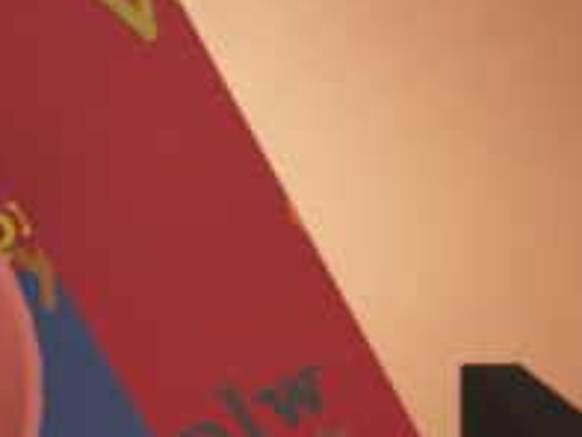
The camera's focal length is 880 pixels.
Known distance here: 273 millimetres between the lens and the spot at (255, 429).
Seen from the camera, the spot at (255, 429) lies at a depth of 273 millimetres.
